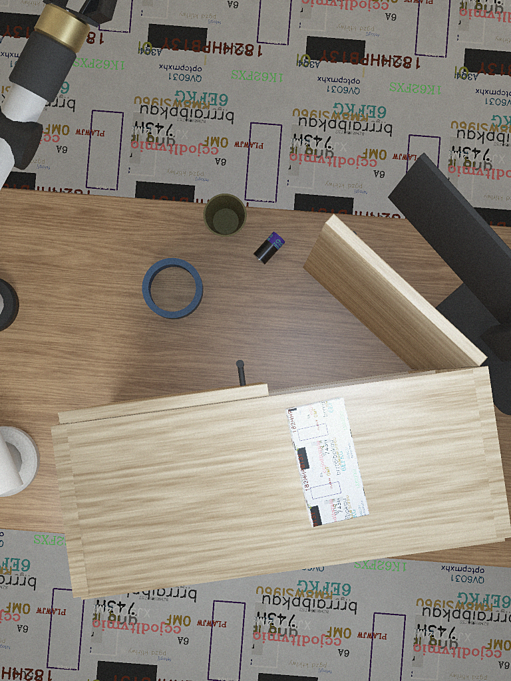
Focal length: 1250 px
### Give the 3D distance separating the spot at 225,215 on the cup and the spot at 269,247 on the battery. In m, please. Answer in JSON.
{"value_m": 0.09}

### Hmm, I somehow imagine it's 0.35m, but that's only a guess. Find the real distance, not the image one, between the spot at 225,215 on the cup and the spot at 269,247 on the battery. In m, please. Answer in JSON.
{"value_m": 0.09}

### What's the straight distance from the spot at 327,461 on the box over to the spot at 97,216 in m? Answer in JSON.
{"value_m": 0.83}

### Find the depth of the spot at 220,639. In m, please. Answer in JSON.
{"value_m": 2.86}

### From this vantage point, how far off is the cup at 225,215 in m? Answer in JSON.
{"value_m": 2.04}

